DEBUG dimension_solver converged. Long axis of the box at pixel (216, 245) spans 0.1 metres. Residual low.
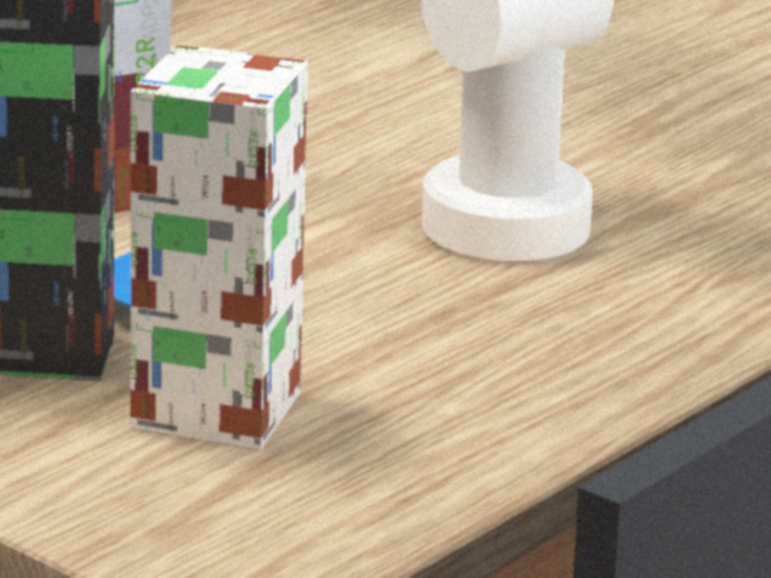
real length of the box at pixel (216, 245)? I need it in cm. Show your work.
Real span ≈ 10.0 cm (as stated)
So the length is 10.0 cm.
